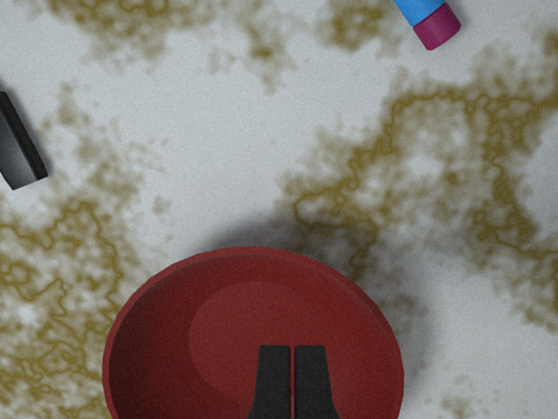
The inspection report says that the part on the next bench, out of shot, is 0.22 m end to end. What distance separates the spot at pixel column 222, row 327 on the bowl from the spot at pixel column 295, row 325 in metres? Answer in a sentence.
The distance from the spot at pixel column 222, row 327 on the bowl to the spot at pixel column 295, row 325 is 0.037 m.
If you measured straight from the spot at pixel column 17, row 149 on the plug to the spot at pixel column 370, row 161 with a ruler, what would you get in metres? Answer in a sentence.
The straight-line distance between the spot at pixel column 17, row 149 on the plug and the spot at pixel column 370, row 161 is 0.157 m.
